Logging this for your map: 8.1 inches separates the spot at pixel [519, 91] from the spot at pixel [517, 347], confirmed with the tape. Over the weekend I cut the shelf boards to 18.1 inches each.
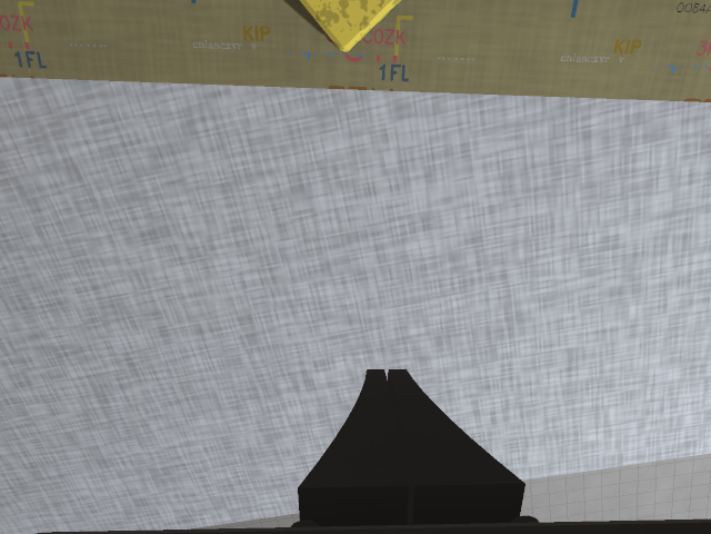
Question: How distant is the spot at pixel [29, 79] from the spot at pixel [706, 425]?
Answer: around 24.3 inches

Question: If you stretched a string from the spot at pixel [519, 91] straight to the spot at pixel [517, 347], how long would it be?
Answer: 8.1 inches

